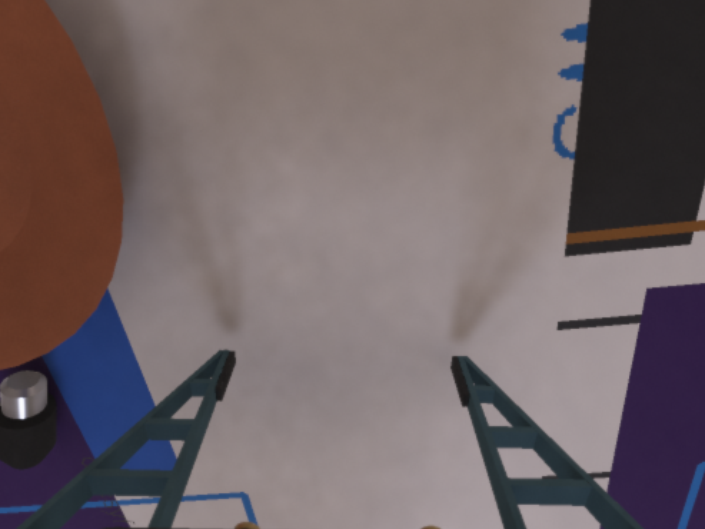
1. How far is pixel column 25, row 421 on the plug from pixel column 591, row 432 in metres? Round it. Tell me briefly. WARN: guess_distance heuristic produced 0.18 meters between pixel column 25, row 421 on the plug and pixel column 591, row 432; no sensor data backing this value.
0.21 meters
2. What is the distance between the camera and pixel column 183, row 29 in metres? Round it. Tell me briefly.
Its depth is about 0.12 meters.
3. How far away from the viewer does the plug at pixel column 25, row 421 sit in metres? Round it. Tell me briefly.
Close to 0.16 meters.
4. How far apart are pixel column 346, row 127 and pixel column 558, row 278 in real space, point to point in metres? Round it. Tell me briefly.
0.08 meters
